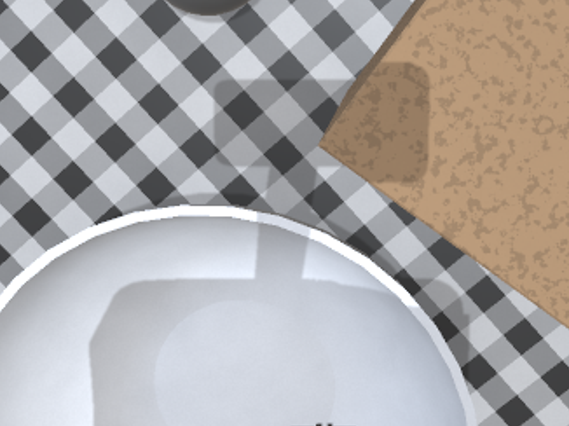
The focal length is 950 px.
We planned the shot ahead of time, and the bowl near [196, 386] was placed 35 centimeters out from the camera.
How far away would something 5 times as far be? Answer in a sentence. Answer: That comes to 175 centimeters.
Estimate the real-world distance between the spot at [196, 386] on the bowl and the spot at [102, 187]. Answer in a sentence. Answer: The segment joining the spot at [196, 386] on the bowl and the spot at [102, 187] has a length of 8 centimeters.
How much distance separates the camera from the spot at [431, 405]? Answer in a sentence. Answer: In camera coordinates, the spot at [431, 405] has a depth of 31 centimeters.
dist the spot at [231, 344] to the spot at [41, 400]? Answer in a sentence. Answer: Measured in 3D, the distance from the spot at [231, 344] to the spot at [41, 400] is 7 centimeters.
